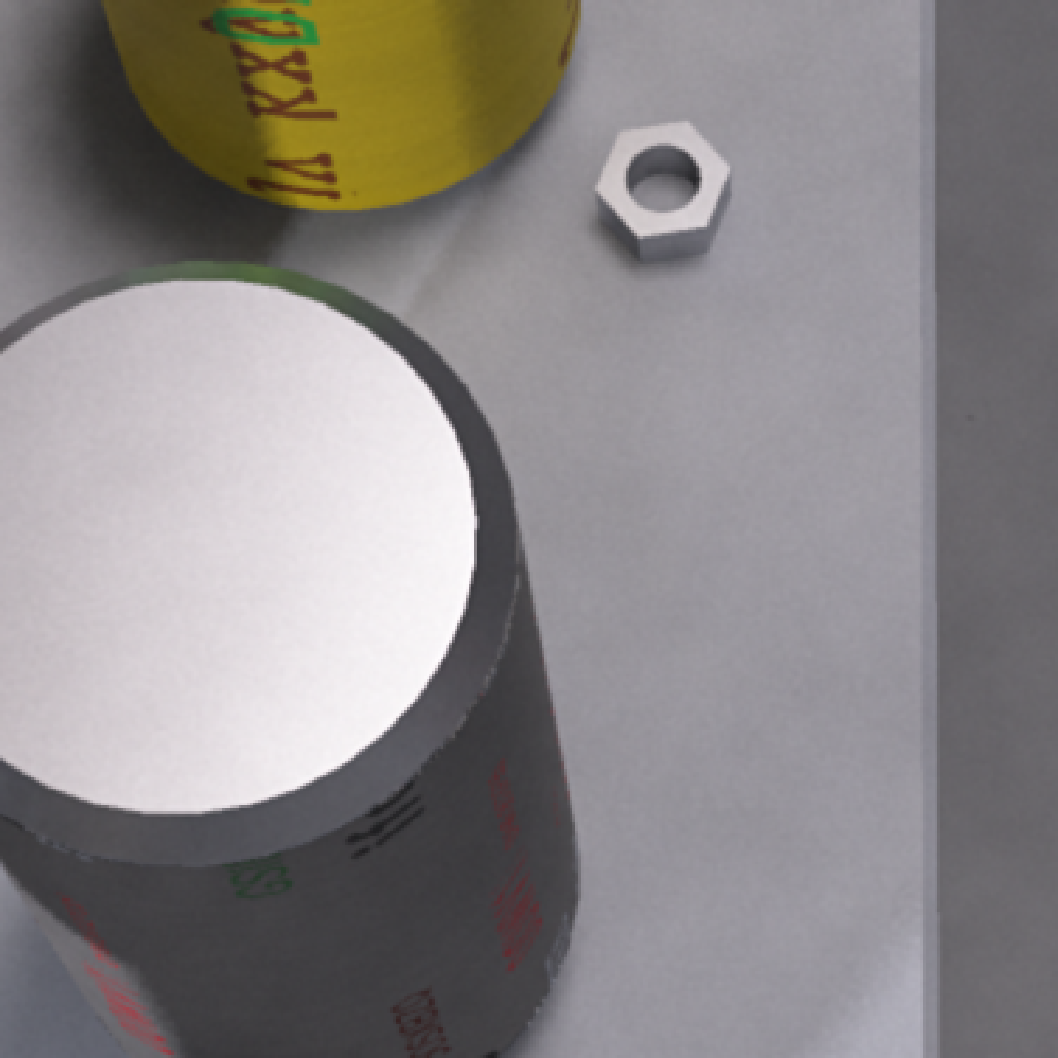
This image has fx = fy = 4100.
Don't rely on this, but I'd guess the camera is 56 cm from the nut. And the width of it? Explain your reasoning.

Depth ≈ 55.3 cm
Edge pixels: (599, 202), (730, 181)
Size in pixels = sqrt((730 - 599)^2 + (202 - 181)^2) = 133 px
Actual size = depth * size in pixels / focal length = 55.3 * 133 / 4100 = 1.8 cm
